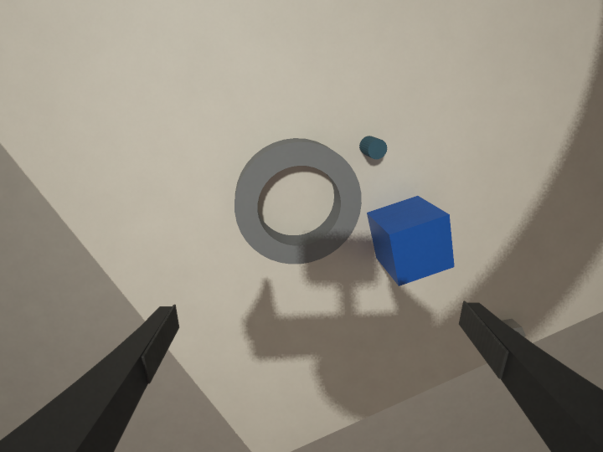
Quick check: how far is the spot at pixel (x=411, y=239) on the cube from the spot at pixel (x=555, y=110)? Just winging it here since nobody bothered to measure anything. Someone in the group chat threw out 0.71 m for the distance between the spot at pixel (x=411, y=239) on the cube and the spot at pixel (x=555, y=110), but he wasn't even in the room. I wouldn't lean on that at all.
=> 0.205 m
